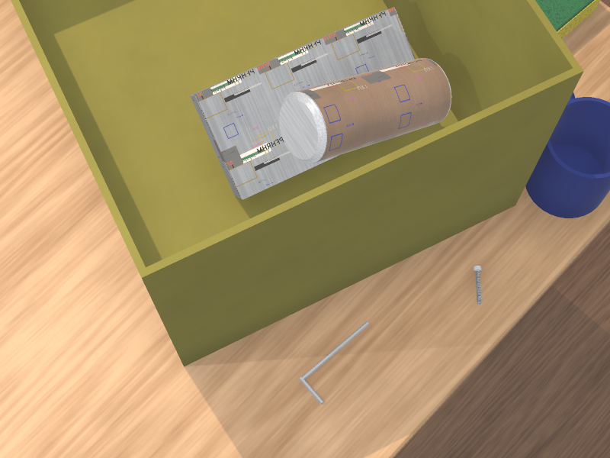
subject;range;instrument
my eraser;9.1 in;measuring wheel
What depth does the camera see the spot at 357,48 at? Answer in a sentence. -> The spot at 357,48 has a depth from the camera of 32 in.
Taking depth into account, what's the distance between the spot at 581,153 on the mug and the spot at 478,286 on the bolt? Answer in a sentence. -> A straight line from the spot at 581,153 on the mug to the spot at 478,286 on the bolt would be 5.9 in long.
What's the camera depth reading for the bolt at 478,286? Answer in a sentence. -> In camera coordinates, the bolt at 478,286 has a depth of 31.9 in.
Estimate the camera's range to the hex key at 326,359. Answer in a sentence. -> The camera sees the hex key at 326,359 at a depth of 31.1 in.
